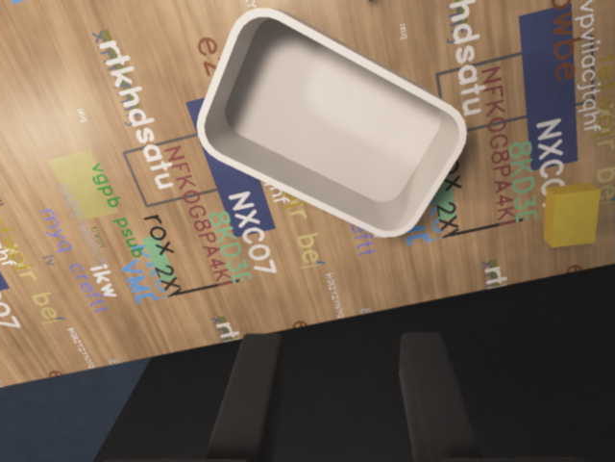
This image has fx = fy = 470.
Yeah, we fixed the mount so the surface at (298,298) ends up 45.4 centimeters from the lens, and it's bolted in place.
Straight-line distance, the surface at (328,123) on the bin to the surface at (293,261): 13.1 centimeters.
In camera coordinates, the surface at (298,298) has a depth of 45.4 centimeters.
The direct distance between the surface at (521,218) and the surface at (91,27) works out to 38.1 centimeters.
